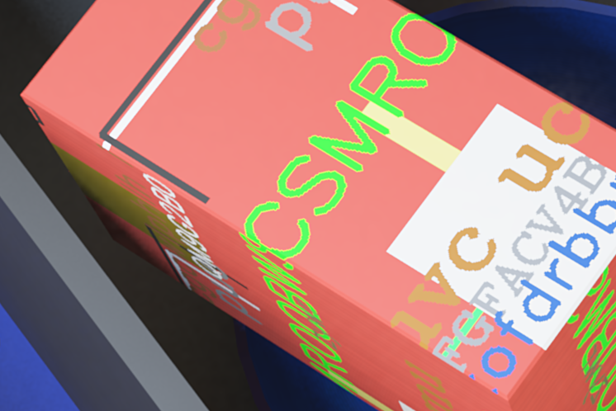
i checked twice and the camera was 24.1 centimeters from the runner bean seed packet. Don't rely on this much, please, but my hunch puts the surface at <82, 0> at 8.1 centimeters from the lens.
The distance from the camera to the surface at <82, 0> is 95.1 centimeters.
